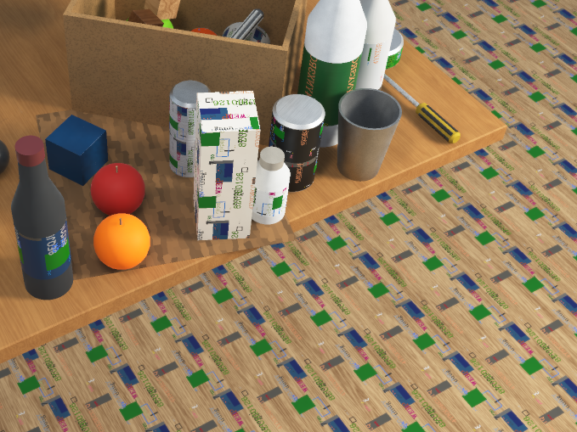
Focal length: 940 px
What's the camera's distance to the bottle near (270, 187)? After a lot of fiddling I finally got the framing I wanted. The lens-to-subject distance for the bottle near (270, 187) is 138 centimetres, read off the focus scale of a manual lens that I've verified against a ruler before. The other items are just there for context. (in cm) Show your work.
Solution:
Distance from the camera = 138.0 cm, as given
No estimate is needed, so the answer is 138.0 cm.
